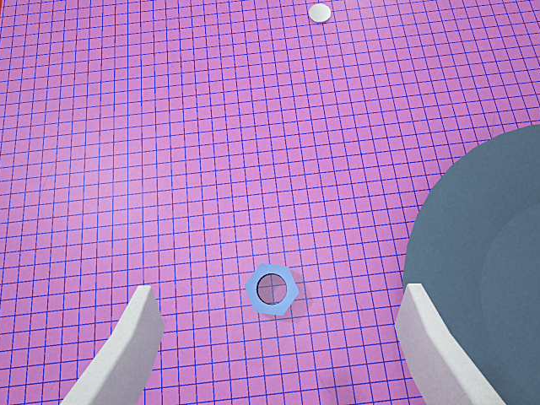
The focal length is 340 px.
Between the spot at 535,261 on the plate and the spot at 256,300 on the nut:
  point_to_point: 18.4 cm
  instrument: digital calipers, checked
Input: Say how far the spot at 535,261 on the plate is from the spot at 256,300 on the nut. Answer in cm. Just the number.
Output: 18.4
